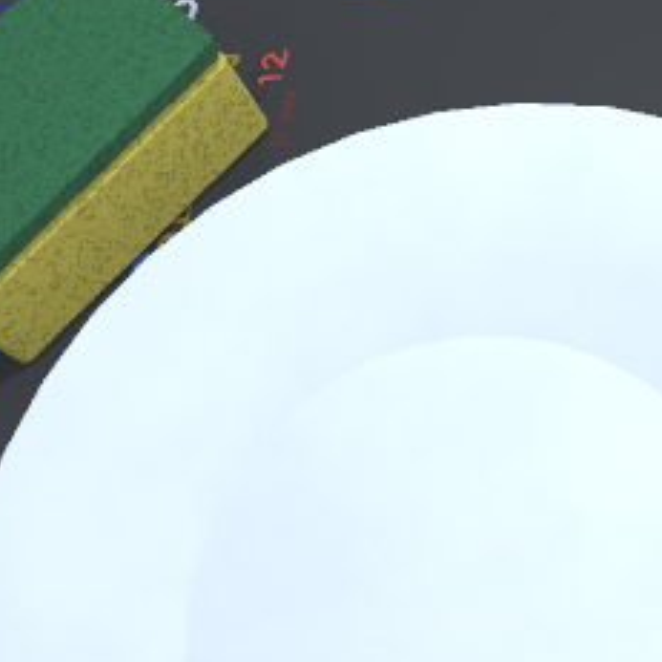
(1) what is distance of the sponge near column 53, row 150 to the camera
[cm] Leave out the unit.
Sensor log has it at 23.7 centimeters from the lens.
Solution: 23.7
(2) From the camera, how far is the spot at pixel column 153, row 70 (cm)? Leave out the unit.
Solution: 23.6
